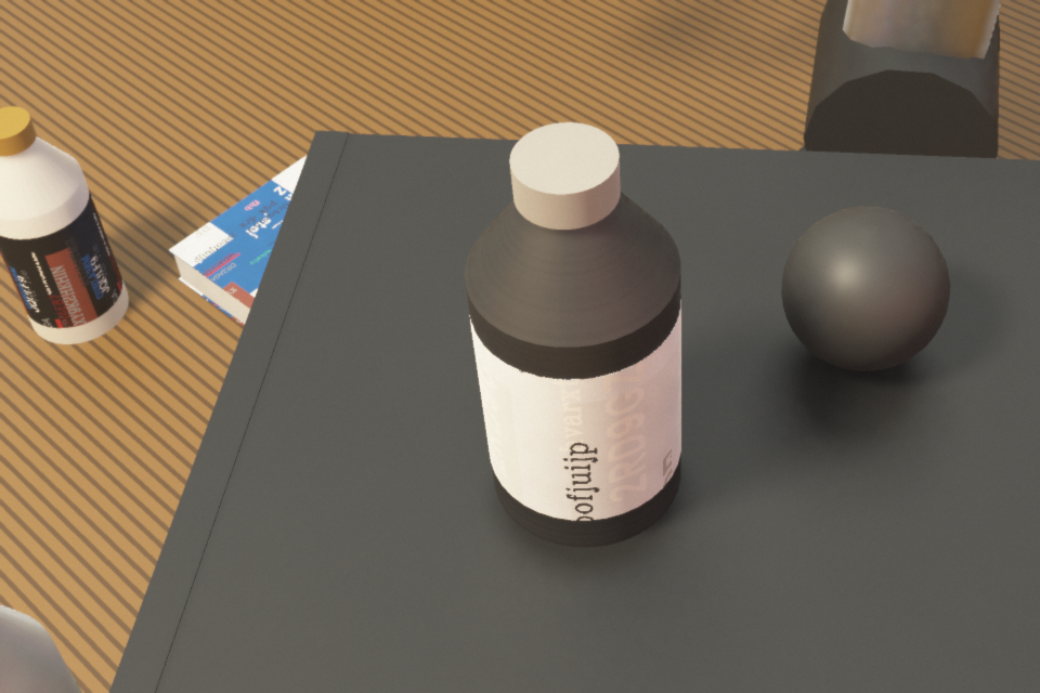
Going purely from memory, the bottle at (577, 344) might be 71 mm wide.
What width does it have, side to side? 61 mm
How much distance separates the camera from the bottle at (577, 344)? 436 mm
